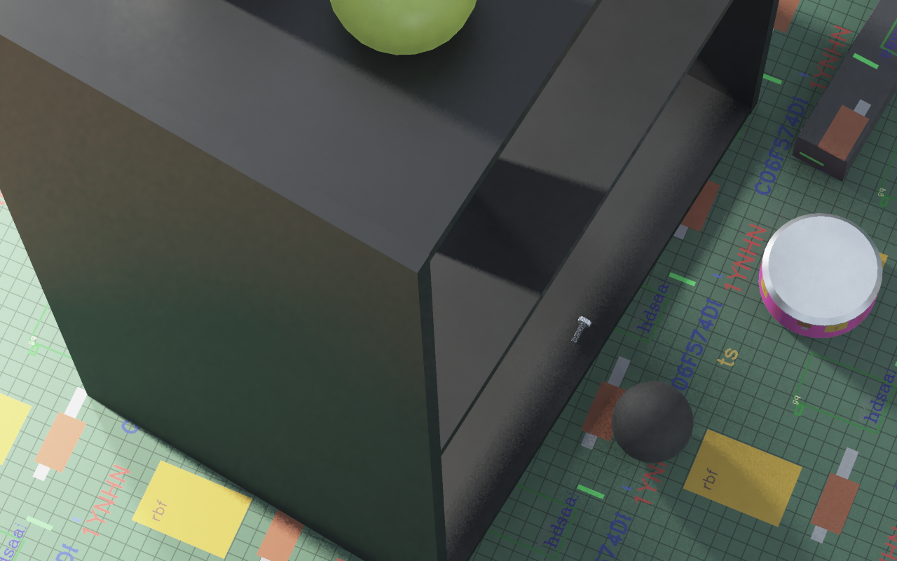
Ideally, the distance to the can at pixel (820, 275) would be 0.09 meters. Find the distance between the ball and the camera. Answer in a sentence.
The camera is separated from the ball by 1.94 meters.
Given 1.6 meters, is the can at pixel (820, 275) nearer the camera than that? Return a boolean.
false
